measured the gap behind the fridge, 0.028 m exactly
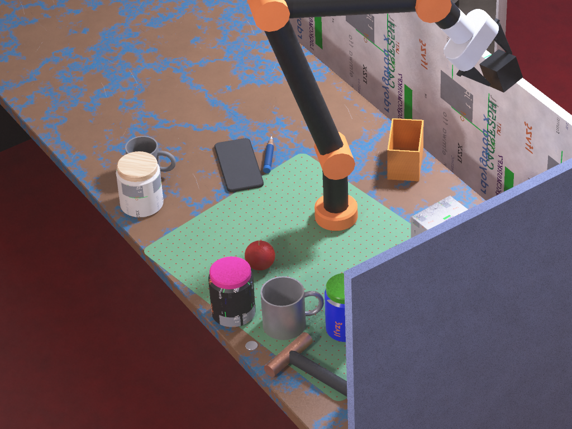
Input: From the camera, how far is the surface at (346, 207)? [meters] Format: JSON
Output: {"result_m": 3.69}
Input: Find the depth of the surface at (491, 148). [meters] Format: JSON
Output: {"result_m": 3.85}
